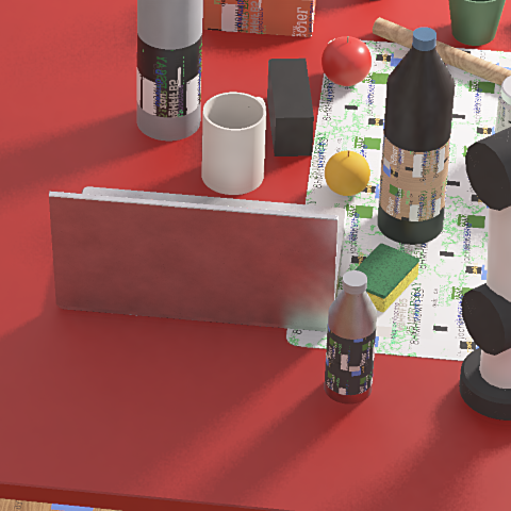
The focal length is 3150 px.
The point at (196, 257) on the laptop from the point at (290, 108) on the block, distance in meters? 0.42
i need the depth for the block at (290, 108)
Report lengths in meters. 4.27
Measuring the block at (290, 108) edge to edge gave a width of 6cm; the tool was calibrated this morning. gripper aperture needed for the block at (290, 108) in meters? 0.06
